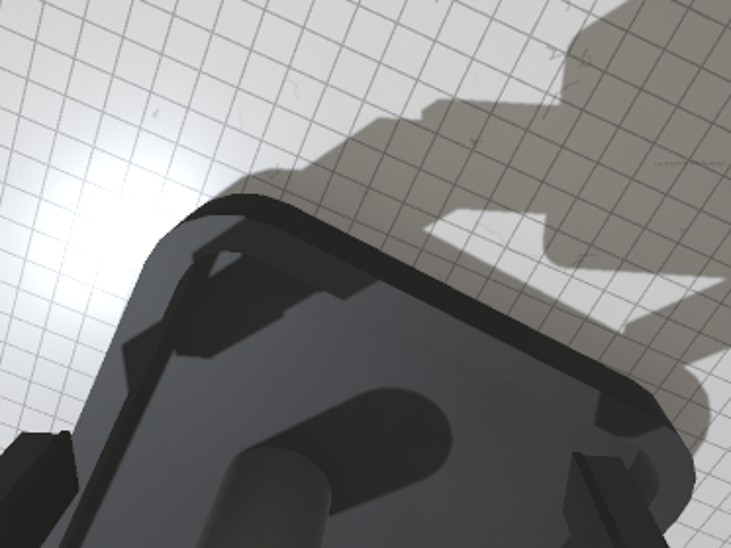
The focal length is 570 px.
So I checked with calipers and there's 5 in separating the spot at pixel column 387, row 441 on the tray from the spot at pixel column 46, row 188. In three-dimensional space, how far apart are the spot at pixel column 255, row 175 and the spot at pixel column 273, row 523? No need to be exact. 4 in
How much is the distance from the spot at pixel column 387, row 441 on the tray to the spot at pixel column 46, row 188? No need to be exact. 5 in
